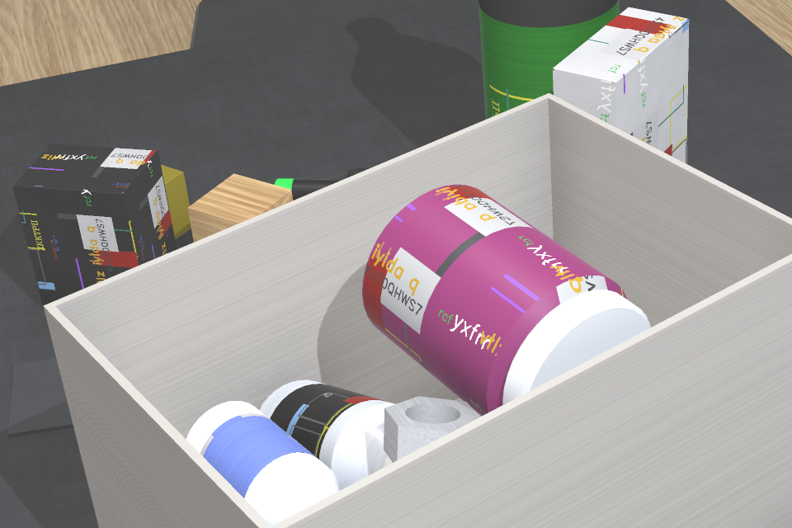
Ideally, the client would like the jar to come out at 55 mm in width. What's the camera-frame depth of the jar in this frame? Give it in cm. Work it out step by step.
Actual size ≈ 8.2 cm
Edges: (435, 376), (549, 238)
Size in pixels = √((549 - 435)² + (376 - 238)²) = 179 px
Focal length ≈ 1590 px
Depth = focal length · actual size / size in pixels = 1590 · 8.2 / 179 = 72.8 cm
